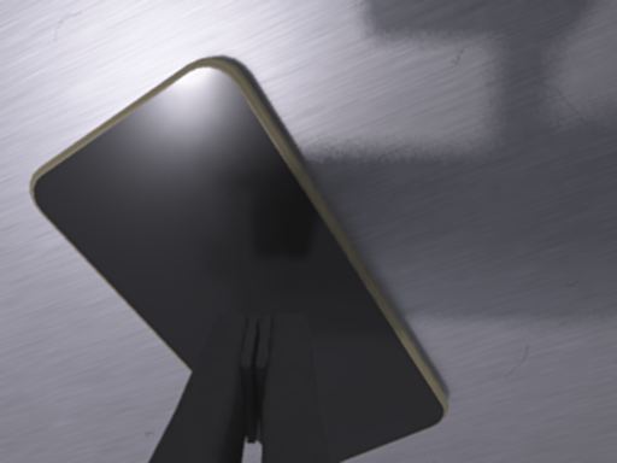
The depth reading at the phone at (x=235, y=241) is 12.6cm.
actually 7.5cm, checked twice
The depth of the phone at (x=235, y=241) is 7.5cm.
